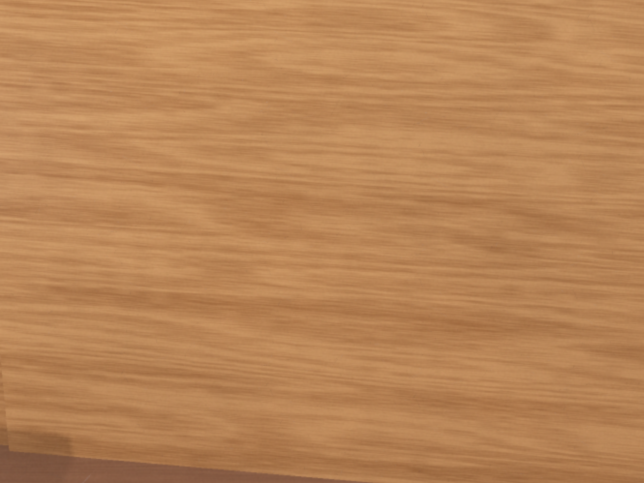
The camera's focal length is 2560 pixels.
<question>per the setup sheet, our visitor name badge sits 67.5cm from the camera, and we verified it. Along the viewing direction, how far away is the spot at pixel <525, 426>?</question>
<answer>roughly 103.4cm</answer>
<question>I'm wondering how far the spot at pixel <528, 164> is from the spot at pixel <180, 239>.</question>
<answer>roughly 14.2cm</answer>
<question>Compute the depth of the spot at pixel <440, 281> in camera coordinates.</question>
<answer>roughly 99.9cm</answer>
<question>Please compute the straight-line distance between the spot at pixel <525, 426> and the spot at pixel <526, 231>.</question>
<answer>roughly 9.5cm</answer>
